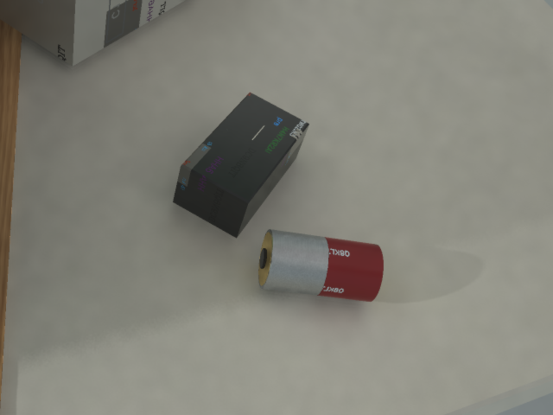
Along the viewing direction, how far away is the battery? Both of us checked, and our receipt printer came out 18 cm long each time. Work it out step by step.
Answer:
Actual size: about 5.3 cm
Edge pixels: (259, 257), (382, 275)
Size in the image = sqrt((382 - 259)^2 + (275 - 257)^2) = 124 px
Focal length: about 690 px
Depth = focal length * actual size / size in the image = 690 * 5.3 / 124 = 29.5 cm
